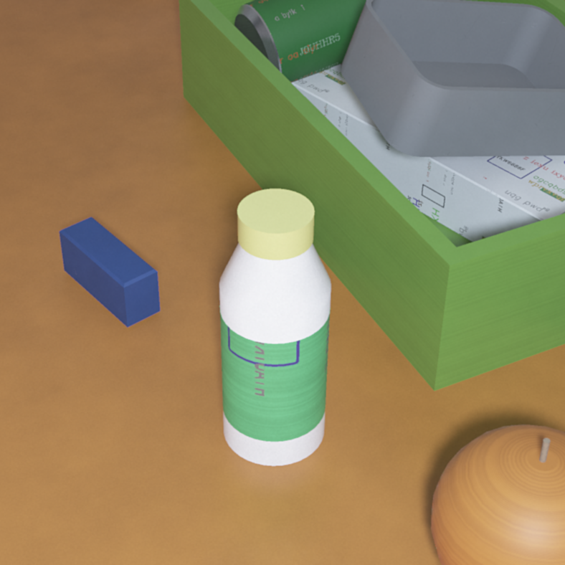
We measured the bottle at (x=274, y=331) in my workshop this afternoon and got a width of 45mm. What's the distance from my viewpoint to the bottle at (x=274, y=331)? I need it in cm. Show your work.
True size = 4.5 cm (as stated)
Edges: (220, 326), (328, 326)
Size in pixels = 328 - 220 = 108 px
Focal length ≈ 1210 px
Distance = focal length · true size / size in pixels = 1210 · 4.5 / 108 = 50.4 cm
